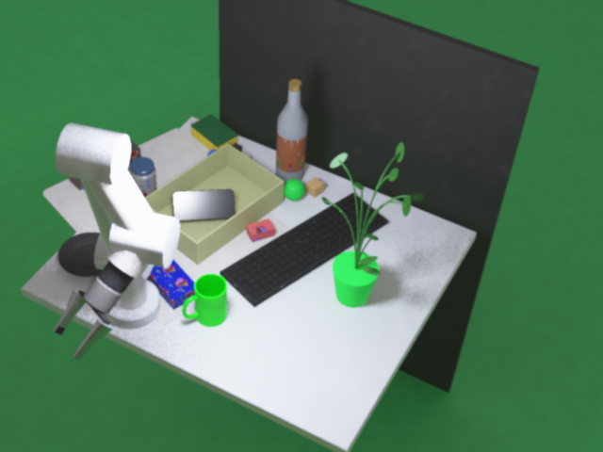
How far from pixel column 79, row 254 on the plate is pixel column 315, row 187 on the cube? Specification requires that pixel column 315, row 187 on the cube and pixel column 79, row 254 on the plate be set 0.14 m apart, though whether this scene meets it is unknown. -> 0.61 m
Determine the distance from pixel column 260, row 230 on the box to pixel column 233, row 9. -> 0.63 m
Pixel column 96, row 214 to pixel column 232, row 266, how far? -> 0.49 m
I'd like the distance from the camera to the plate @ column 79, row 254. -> 2.4 m
